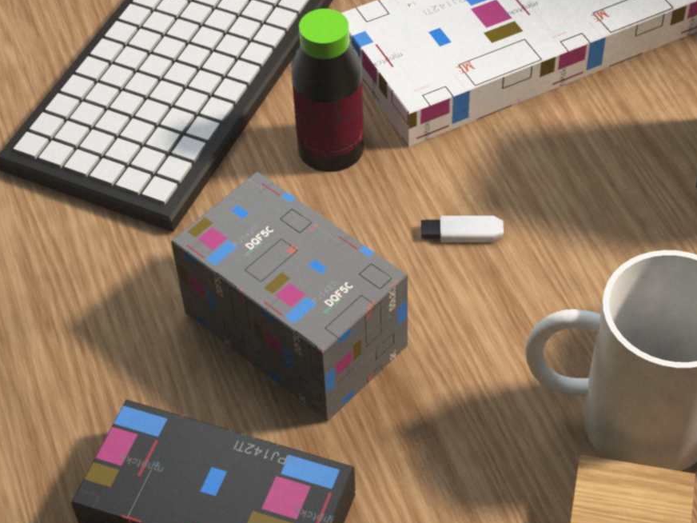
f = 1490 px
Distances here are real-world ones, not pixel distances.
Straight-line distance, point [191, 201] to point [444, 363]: 19.9cm.
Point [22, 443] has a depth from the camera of 84.7cm.
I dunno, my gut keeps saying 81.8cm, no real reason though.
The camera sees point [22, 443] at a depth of 84.7cm.
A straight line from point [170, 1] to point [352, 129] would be 19cm long.
